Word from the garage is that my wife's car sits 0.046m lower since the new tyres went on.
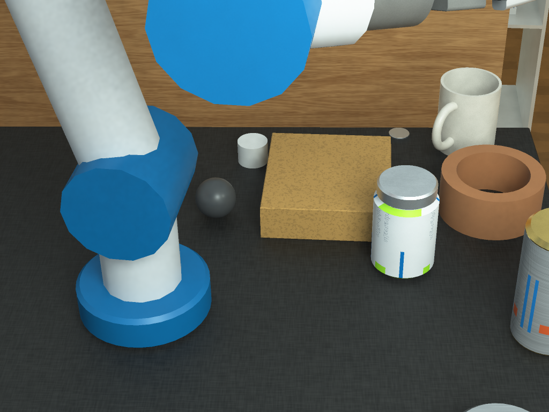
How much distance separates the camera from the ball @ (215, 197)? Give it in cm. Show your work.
True span ≈ 4.2 cm
Edges: (195, 197), (235, 197)
Apparent span = 235 - 195 = 40 px
Focal length ≈ 1050 px
Distance = focal length × true span / apparent span = 1050 × 4.2 / 40 = 110.2 cm
